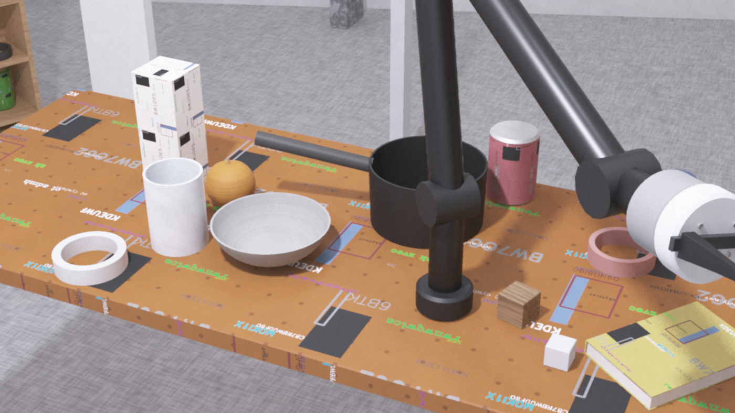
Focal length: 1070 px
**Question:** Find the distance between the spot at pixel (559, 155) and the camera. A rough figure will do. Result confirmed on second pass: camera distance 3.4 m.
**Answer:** 3.4 m.

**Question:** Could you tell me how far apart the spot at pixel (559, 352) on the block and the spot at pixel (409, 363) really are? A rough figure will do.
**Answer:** 0.2 m.

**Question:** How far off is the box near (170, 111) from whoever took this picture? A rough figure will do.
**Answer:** 1.6 m.

